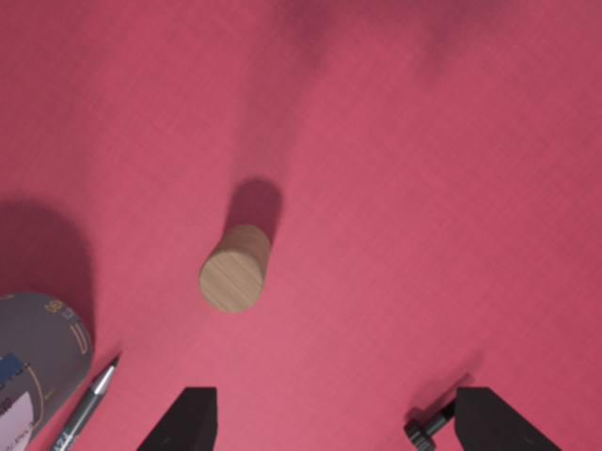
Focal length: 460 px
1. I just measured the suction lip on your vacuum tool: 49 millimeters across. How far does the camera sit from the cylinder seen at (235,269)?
~191 millimeters.
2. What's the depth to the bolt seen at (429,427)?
~257 millimeters.
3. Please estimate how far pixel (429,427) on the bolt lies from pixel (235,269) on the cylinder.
~151 millimeters.
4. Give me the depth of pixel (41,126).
~235 millimeters.
